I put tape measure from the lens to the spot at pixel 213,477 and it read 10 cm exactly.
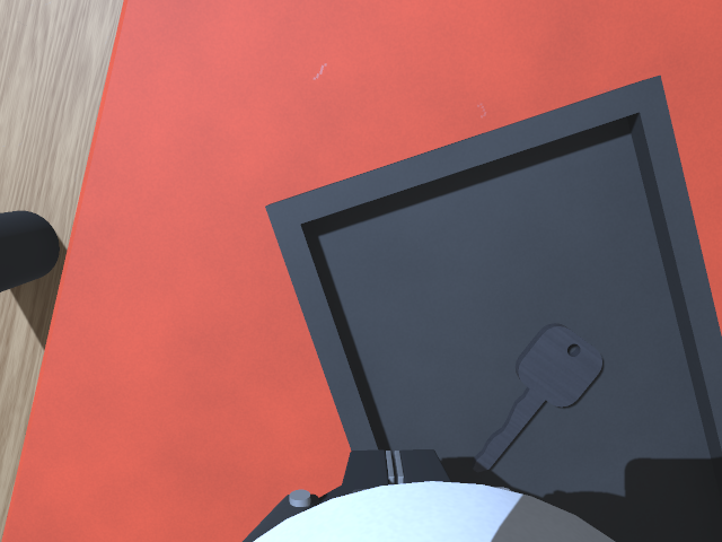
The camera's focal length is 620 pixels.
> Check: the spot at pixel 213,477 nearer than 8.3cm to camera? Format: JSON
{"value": false}
